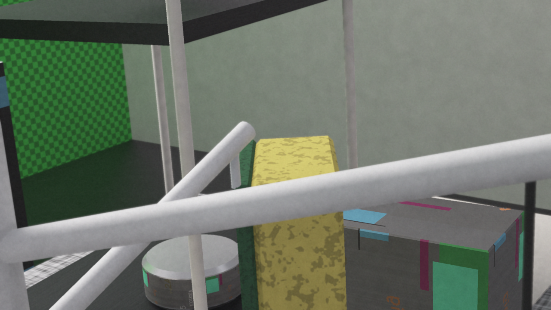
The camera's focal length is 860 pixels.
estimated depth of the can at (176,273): 67.7 cm
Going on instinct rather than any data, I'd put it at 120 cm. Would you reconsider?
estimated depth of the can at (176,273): 67.7 cm
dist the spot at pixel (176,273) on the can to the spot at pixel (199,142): 340.8 cm
